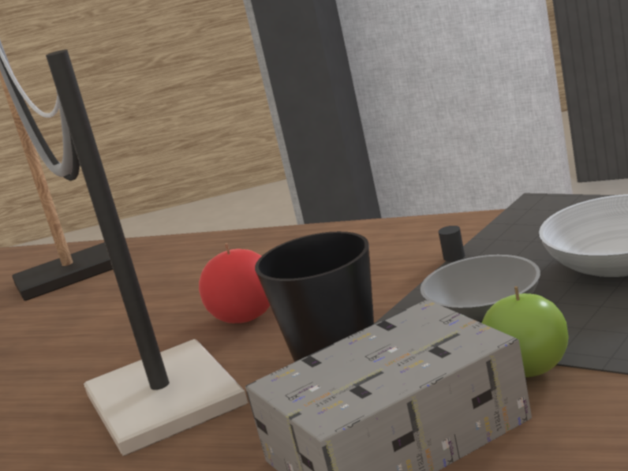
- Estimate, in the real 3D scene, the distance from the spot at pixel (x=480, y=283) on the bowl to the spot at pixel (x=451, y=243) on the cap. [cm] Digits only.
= 7.9
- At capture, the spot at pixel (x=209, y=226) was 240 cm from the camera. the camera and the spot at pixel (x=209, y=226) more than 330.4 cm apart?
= no
